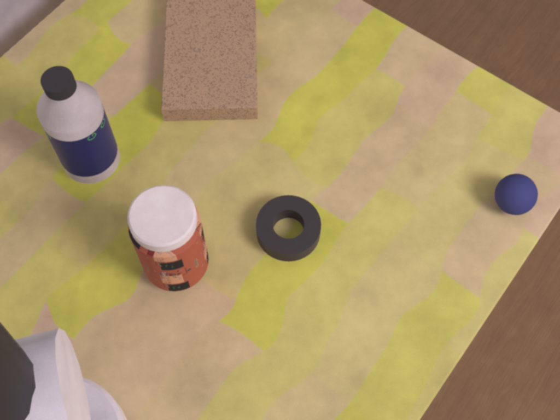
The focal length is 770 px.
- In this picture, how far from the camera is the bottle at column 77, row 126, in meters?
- 0.727 m
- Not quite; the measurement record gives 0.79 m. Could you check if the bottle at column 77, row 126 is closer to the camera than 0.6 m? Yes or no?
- No
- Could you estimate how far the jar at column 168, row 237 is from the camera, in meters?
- 0.726 m
